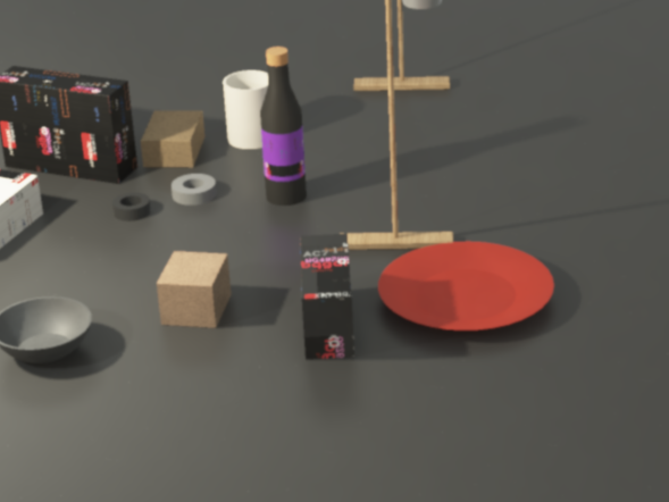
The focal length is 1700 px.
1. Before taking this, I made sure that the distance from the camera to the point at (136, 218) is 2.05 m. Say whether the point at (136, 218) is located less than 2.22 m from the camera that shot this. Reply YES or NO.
YES
